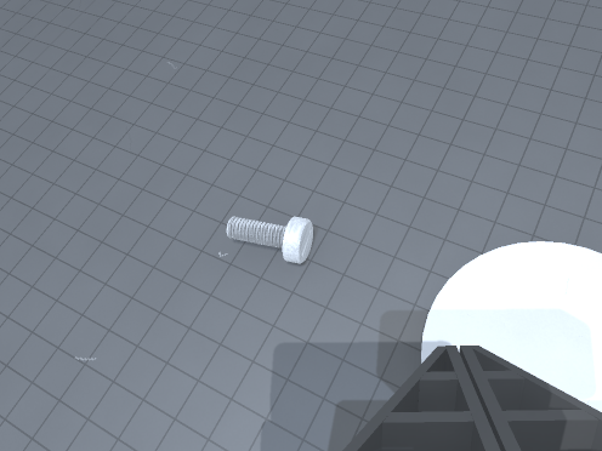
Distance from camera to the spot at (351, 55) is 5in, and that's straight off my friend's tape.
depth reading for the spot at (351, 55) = 5in
